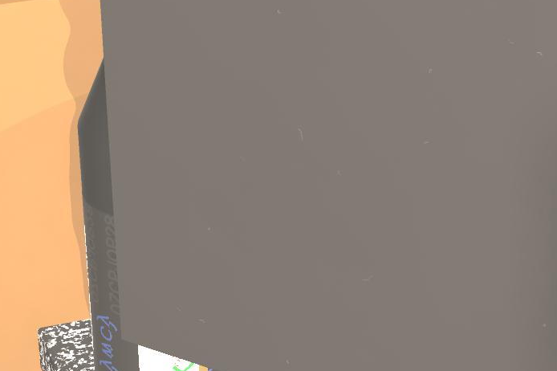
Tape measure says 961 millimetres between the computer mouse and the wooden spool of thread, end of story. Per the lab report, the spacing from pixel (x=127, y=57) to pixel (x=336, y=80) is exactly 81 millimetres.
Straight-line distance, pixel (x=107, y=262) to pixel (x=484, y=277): 191 millimetres.
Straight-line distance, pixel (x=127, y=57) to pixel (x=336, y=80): 81 millimetres.
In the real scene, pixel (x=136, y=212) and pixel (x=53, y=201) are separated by 281 millimetres, point to point.
